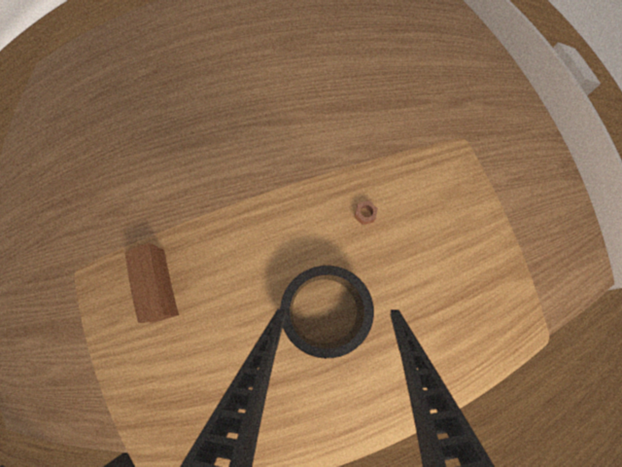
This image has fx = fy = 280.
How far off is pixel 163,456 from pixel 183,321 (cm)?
20 centimetres
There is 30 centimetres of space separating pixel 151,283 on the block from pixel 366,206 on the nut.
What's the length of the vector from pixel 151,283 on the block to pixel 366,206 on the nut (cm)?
30 centimetres
